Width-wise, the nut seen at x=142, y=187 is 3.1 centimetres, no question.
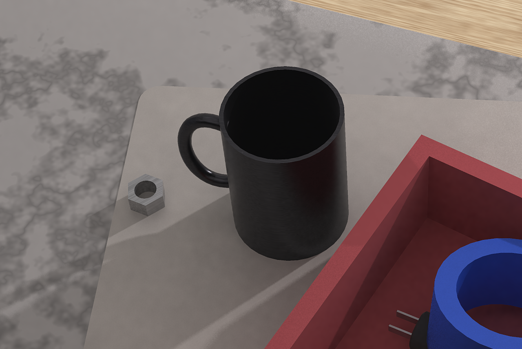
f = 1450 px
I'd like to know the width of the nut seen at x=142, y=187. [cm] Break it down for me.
Physical span = 3.1 cm (given)
So the width is 3.1 cm.
